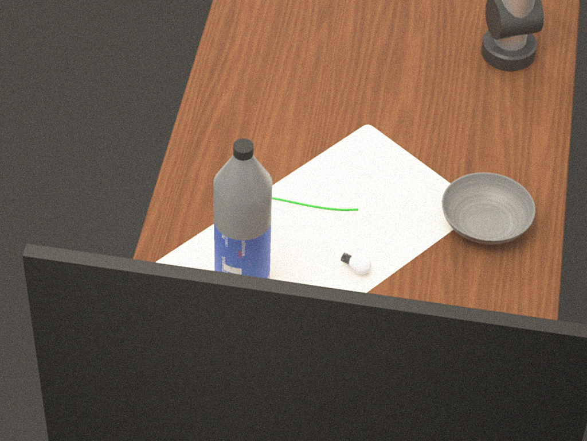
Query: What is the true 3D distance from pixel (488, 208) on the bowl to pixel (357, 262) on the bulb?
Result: About 0.9 ft
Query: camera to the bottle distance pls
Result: About 7.9 ft
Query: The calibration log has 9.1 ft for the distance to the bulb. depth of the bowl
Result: About 9.5 ft
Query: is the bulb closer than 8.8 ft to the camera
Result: No
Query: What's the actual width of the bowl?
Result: About 0.5 ft
